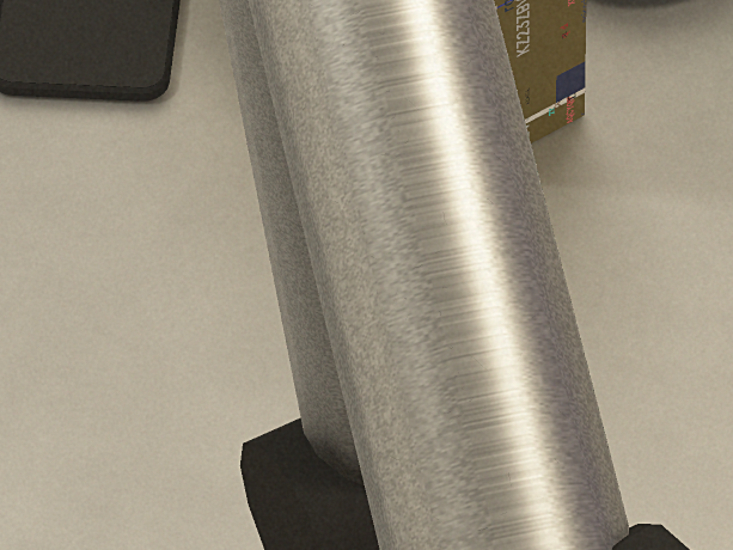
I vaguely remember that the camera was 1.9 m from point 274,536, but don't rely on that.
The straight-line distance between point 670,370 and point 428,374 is 0.64 m.
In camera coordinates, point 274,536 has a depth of 1.82 m.
